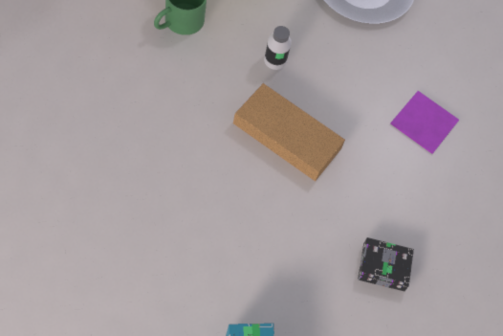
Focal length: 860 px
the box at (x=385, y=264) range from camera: 144 centimeters
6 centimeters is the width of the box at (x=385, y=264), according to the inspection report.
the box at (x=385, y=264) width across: 6 centimeters
